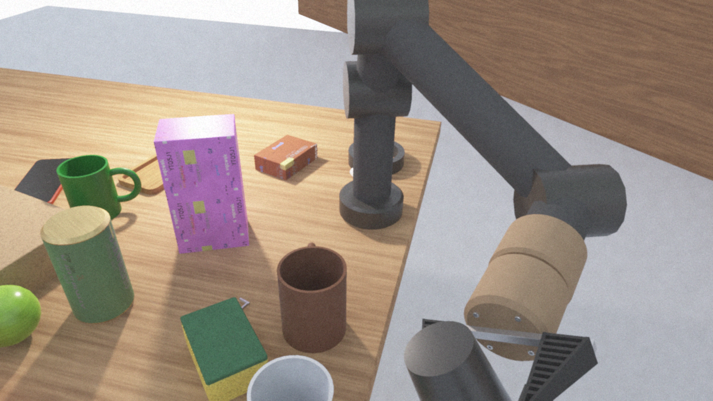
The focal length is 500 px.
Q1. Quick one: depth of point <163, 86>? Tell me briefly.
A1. Around 362.6cm.

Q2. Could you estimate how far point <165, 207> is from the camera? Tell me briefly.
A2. Looks like 75.8cm.

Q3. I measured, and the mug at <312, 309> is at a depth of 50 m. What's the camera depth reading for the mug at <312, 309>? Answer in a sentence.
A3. Roughly 50.1cm. The 50 m figure must have the wrong number or unit.

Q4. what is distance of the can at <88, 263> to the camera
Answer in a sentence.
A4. It's 51.8cm away.

